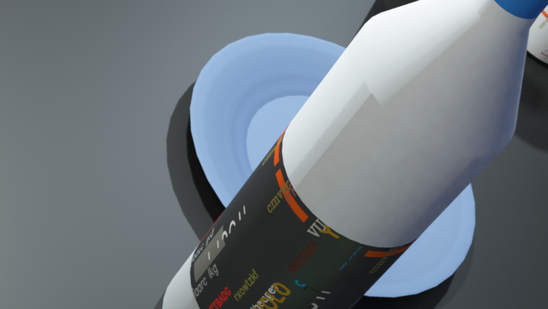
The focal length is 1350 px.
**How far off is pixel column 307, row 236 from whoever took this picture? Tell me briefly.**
0.668 m from the camera.

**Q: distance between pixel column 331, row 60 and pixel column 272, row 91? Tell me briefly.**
About 0.061 m.

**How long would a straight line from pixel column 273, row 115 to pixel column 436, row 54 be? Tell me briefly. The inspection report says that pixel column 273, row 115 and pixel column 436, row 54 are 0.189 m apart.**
From what you told me, 0.189 m.

